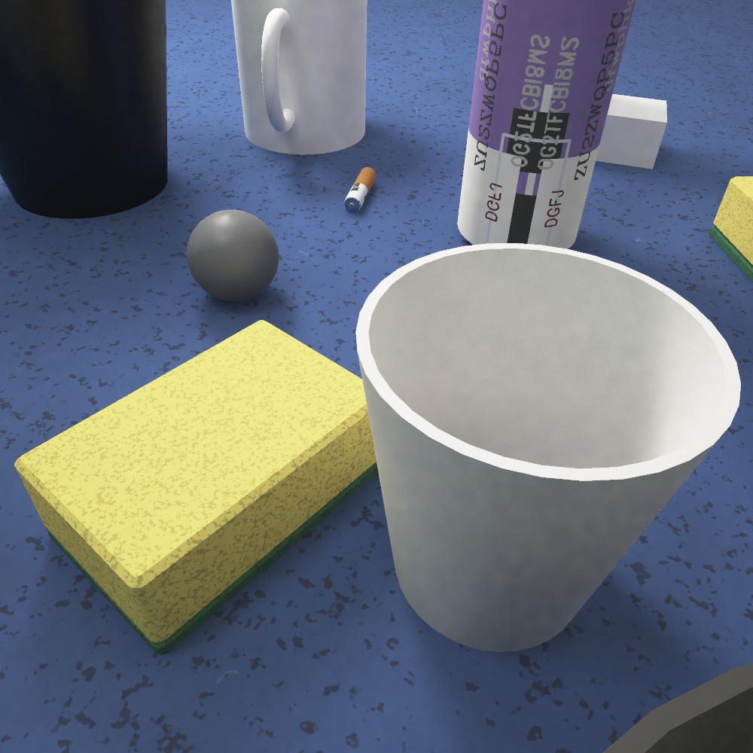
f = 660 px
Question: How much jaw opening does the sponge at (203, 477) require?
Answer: ~71 millimetres

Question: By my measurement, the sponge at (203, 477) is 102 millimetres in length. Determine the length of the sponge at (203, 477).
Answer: 102 millimetres

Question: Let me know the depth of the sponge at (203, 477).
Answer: ~191 millimetres

